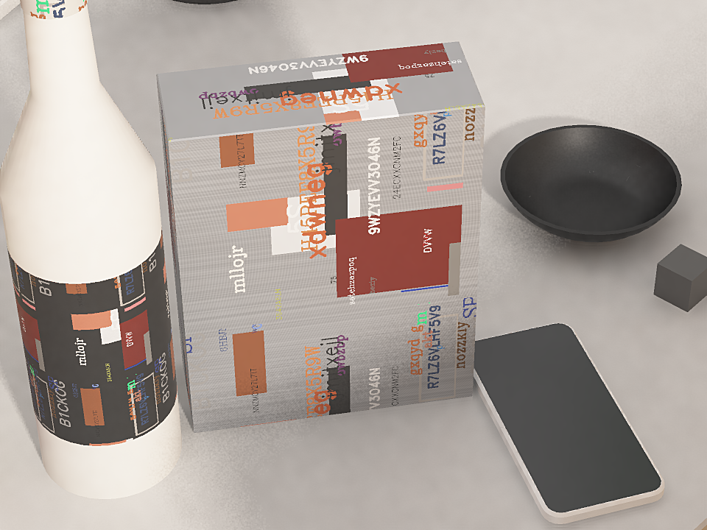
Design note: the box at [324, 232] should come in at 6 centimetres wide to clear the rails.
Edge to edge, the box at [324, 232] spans 16 centimetres.
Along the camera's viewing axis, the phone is 103 centimetres out.
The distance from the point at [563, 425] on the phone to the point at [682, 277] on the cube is 13 centimetres.
